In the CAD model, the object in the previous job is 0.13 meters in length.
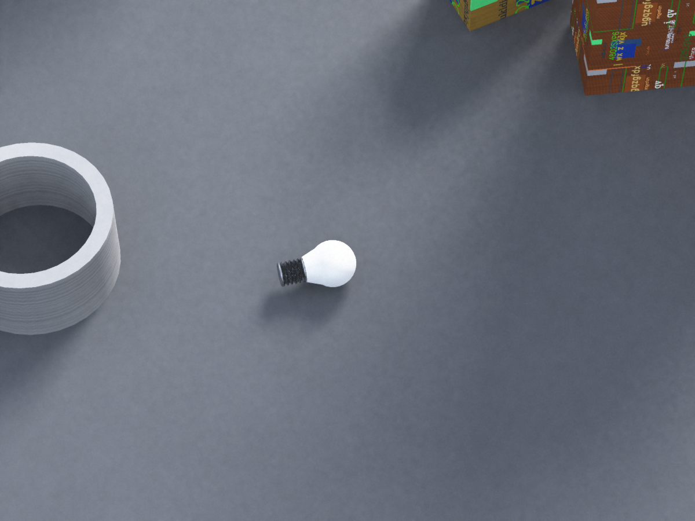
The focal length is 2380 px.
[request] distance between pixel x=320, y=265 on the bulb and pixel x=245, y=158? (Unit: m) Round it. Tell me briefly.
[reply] About 0.1 meters, straight-line.
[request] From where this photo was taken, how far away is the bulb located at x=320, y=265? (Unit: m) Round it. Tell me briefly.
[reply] I'd say 1.3 meters.
